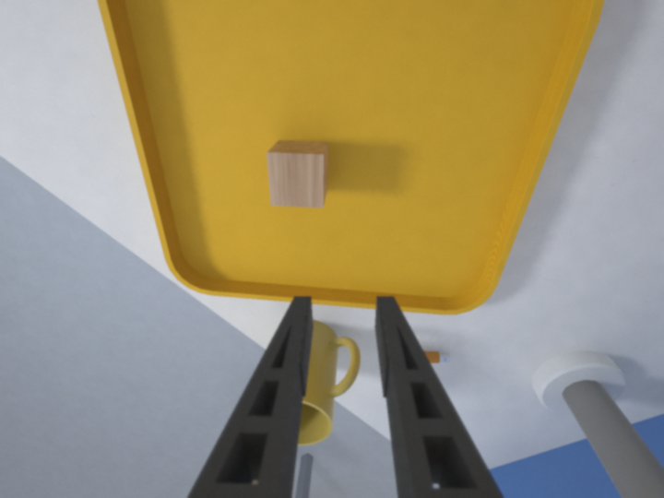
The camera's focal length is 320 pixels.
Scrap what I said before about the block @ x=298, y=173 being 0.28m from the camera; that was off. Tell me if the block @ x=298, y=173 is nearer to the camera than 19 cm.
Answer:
No.
